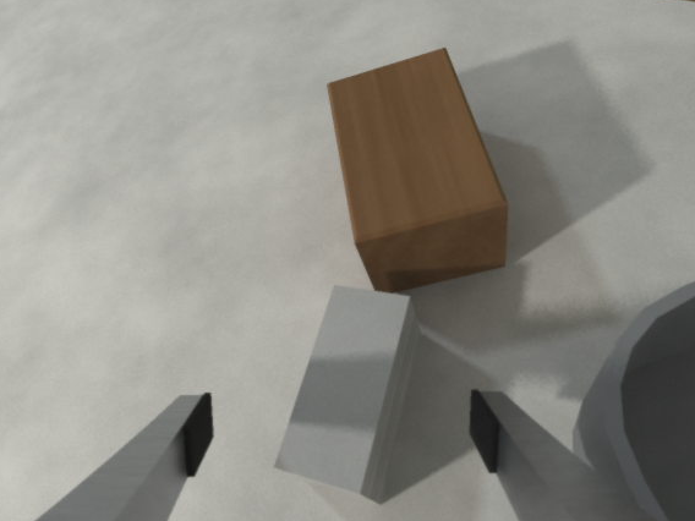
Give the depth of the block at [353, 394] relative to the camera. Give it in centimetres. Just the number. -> 14.1
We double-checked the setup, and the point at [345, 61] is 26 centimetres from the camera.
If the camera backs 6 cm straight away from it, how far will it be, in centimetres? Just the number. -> 32
